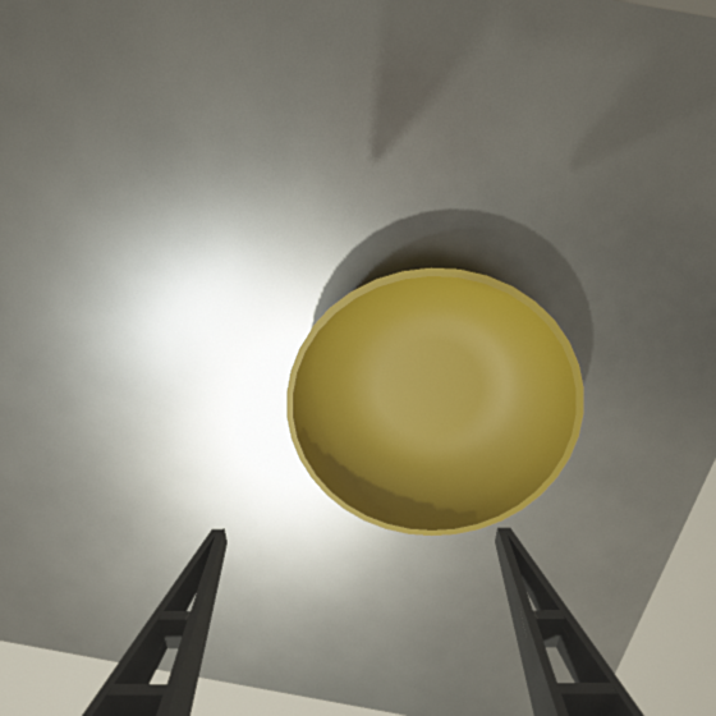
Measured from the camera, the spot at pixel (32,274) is 25.3cm away.
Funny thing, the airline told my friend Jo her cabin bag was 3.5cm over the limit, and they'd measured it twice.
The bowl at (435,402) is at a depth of 25.7cm.
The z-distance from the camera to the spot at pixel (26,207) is 24.2cm.
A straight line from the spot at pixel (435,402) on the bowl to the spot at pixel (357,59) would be 14.7cm long.
